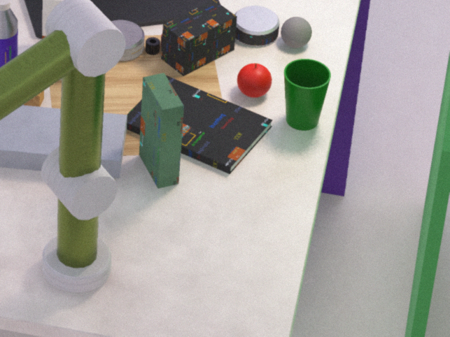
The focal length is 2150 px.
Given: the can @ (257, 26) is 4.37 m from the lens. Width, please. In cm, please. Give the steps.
Distance ≈ 437.0 cm (from the question)
Opposite edges: (236, 26), (278, 26)
Size in the image = 278 − 236 = 42 px
Real size = distance × size in the image / focal length = 437.0 × 42 / 2150 = 8.5 cm
